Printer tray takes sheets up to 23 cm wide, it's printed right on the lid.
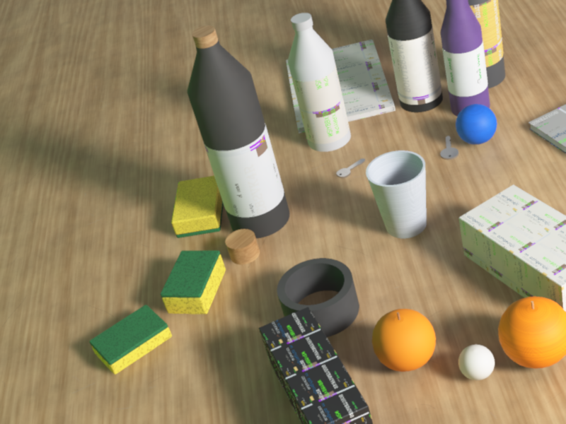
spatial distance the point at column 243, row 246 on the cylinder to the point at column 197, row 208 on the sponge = 13 cm
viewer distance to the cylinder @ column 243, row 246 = 137 cm
